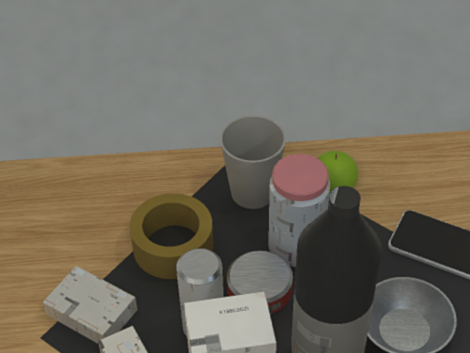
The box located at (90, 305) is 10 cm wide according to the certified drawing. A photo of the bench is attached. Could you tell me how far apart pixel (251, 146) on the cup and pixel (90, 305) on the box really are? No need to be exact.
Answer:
About 32 cm.
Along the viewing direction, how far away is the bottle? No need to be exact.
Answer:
About 95 cm.
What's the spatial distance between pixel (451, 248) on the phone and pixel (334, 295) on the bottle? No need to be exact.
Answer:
About 35 cm.
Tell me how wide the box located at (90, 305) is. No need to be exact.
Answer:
10 cm.
